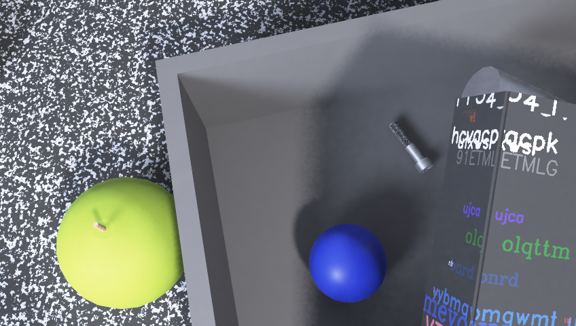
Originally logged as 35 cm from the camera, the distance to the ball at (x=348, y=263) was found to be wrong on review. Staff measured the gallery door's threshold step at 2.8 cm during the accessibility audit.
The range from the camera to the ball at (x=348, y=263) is 27 cm.
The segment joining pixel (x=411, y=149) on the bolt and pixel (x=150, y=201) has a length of 15.3 cm.
